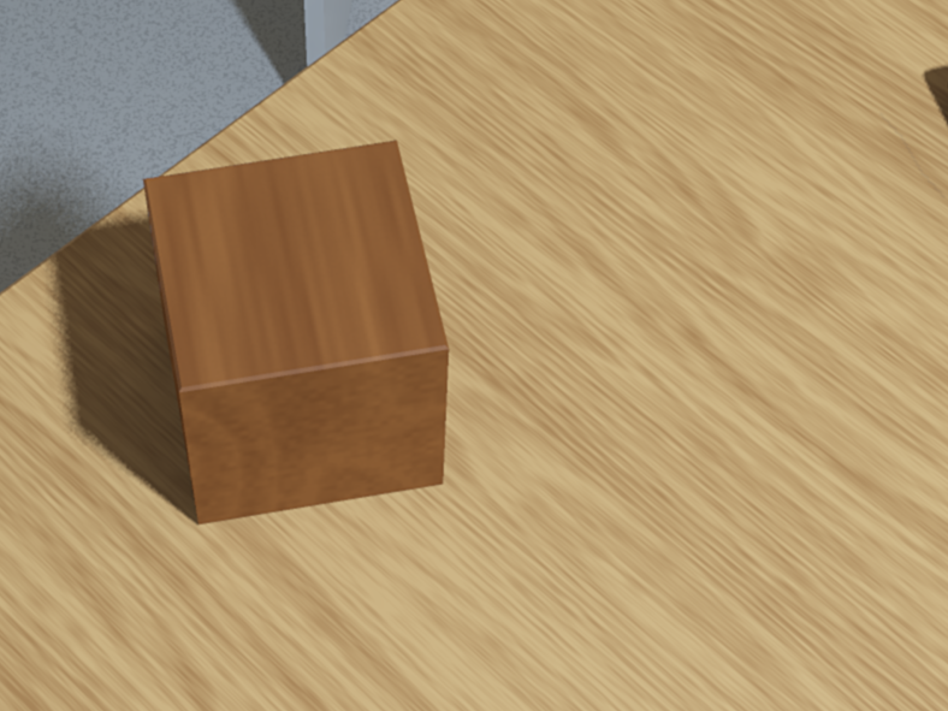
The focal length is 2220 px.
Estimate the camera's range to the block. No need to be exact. approximately 44 cm
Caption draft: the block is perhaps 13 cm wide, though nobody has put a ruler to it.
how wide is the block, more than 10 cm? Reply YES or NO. NO
